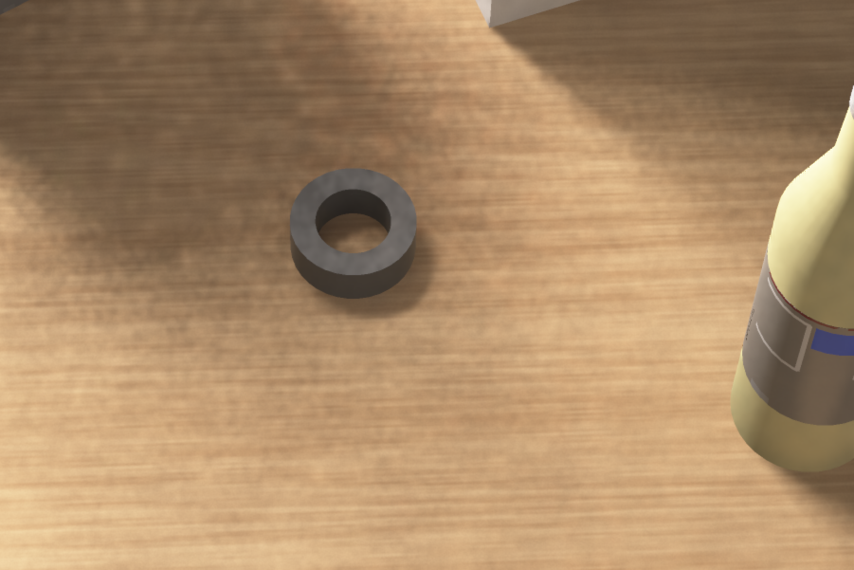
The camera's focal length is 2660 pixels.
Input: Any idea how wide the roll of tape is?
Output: ~5.2 cm.
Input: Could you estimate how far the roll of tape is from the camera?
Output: ~113.5 cm.
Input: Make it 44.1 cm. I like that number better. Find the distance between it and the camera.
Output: ~113.5 cm.
